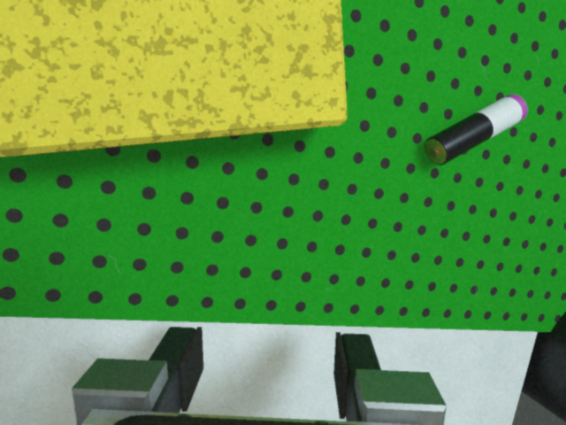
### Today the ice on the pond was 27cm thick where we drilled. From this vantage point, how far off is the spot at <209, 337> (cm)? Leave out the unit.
16

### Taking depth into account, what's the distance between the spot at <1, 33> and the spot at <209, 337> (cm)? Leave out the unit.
12.8

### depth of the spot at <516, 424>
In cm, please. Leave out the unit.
125.9

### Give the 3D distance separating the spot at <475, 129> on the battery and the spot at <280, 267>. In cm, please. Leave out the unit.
10.9

